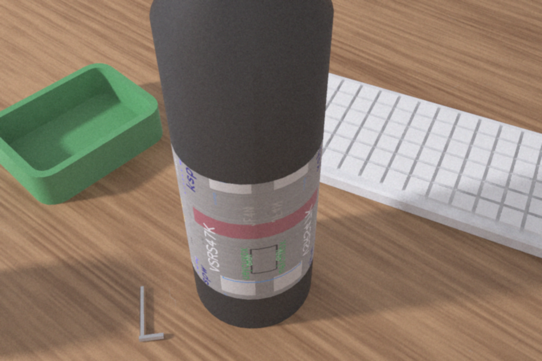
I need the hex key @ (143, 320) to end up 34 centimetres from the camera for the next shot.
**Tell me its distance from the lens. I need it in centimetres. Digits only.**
43.7

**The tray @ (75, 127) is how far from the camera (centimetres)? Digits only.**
57.3

